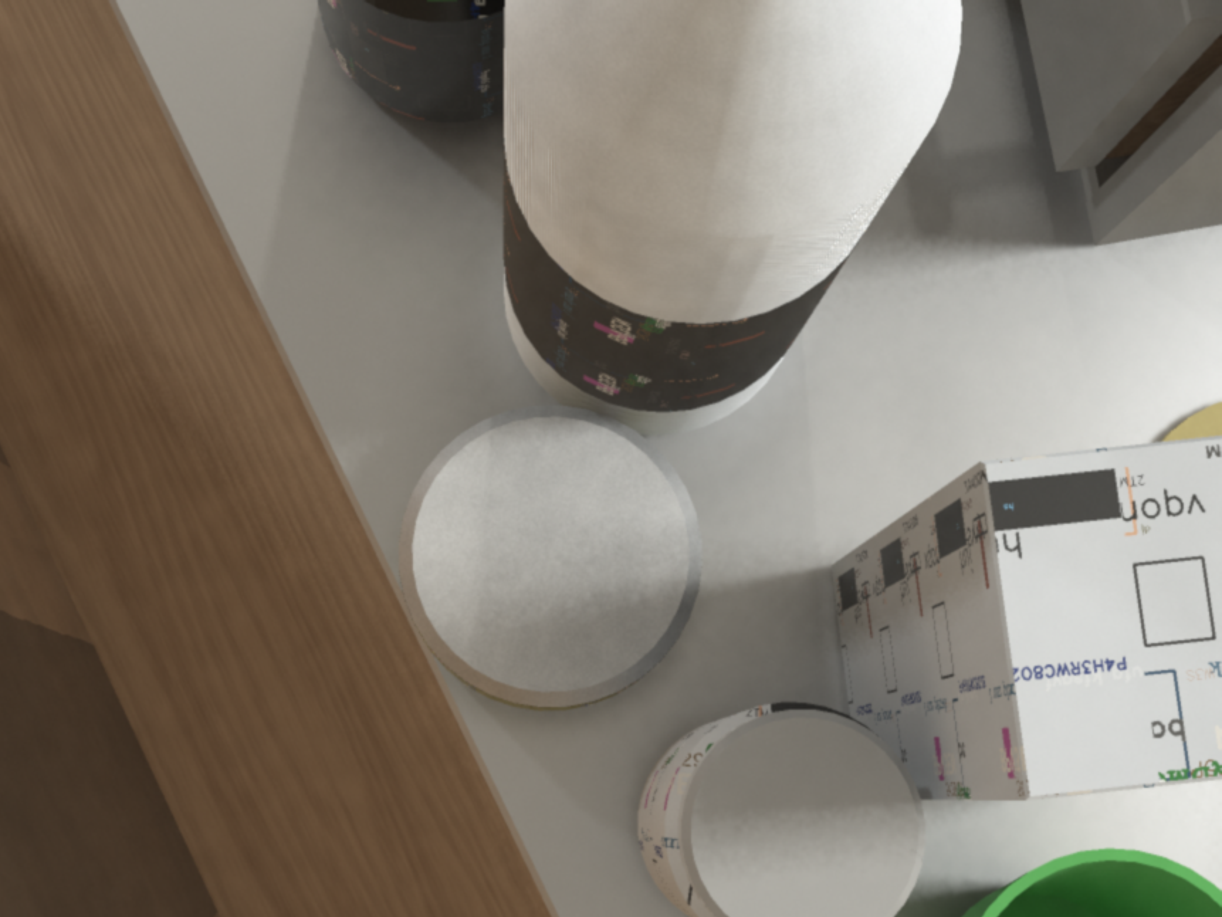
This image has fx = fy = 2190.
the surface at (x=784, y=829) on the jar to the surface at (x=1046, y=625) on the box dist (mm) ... 93
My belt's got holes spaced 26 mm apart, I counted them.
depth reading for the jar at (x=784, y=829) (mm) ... 503
